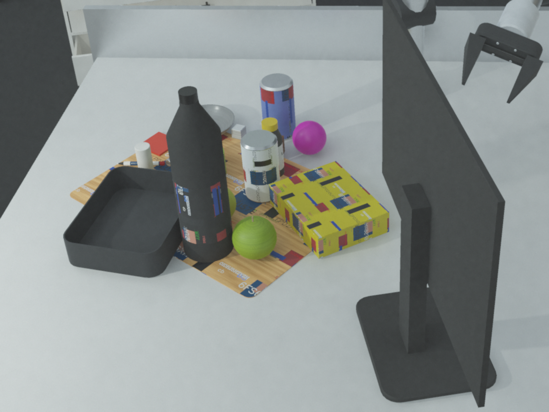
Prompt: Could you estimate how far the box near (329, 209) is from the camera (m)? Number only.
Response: 1.64

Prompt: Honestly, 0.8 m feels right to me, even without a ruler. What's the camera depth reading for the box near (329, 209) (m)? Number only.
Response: 1.64

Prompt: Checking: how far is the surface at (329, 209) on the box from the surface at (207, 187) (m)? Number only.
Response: 0.24

